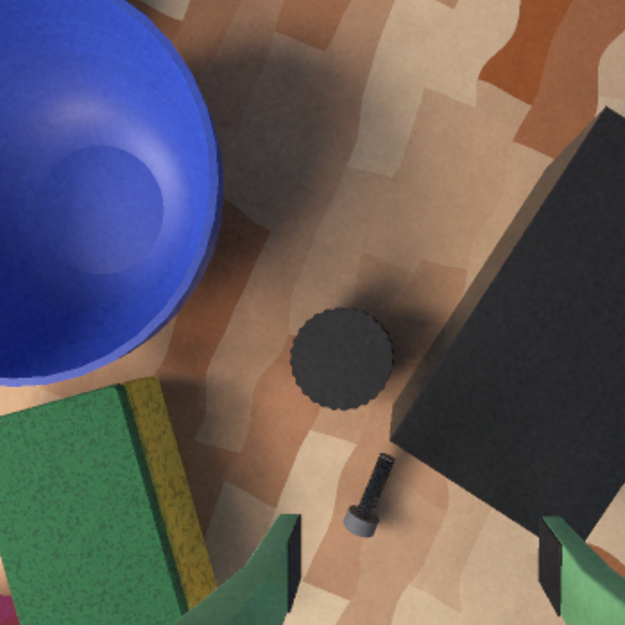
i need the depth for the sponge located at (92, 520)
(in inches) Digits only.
8.8
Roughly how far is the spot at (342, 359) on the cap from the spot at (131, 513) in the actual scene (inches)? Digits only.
4.2
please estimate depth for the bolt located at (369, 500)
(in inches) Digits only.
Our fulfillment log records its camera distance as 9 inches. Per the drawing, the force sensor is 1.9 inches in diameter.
9
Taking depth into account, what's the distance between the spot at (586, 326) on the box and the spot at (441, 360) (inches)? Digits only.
1.9
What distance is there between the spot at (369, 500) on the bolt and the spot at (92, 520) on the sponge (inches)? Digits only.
4.5
